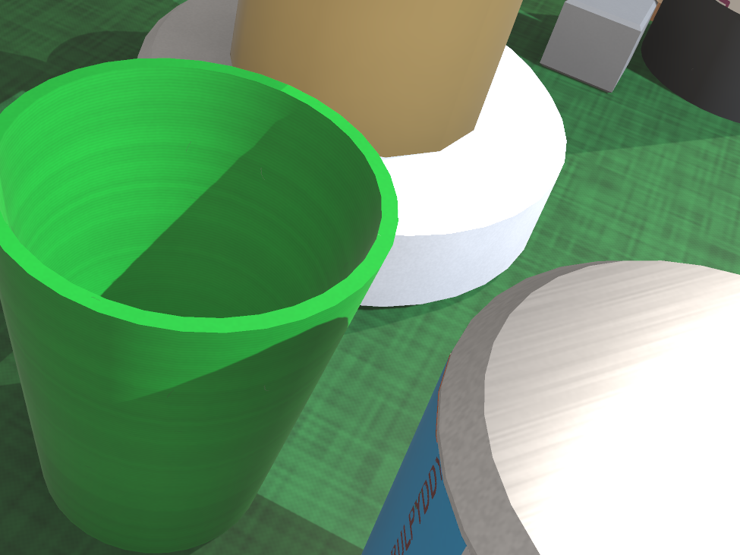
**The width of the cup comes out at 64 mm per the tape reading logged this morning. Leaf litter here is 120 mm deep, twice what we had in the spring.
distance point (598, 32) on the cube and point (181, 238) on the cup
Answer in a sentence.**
From point (598, 32) on the cube to point (181, 238) on the cup it is 207 mm.

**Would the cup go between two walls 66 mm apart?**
Yes.

